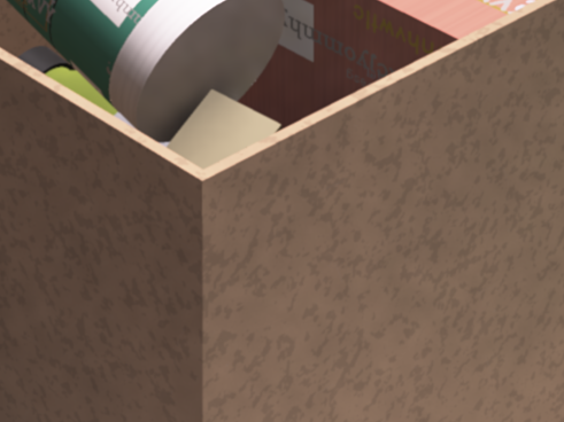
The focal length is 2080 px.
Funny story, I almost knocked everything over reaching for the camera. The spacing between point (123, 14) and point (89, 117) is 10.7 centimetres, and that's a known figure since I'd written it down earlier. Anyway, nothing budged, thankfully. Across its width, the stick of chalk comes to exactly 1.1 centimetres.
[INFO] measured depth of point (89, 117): 78.1 centimetres
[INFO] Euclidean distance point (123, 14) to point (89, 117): 10.7 centimetres
